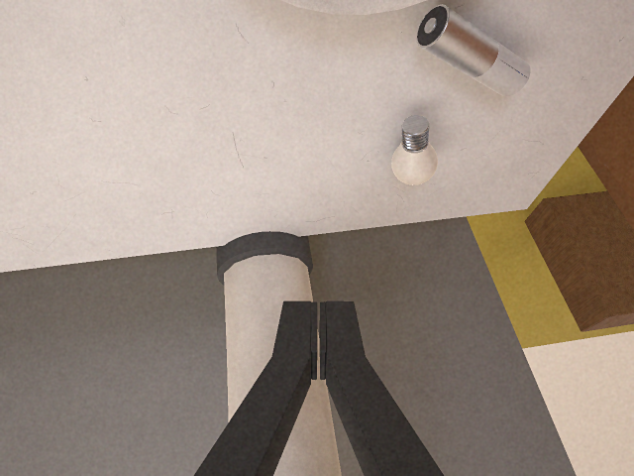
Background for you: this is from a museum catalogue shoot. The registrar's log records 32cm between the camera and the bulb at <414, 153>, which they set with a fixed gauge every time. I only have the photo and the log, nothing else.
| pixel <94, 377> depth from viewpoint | 52cm. |
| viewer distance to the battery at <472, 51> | 25cm. |
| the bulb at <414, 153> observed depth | 32cm. |
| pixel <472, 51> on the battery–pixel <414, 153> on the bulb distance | 9cm. |
